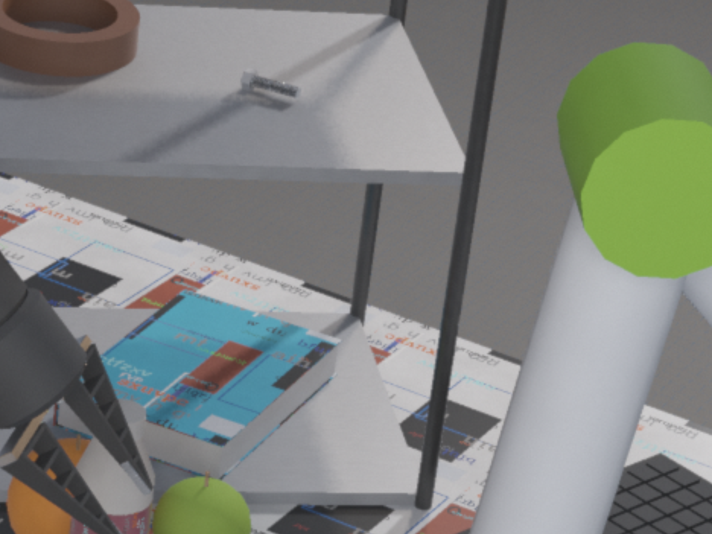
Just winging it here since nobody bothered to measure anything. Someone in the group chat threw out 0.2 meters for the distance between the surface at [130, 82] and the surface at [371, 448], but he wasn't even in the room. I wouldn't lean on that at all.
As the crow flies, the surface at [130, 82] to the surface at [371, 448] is 0.3 meters.
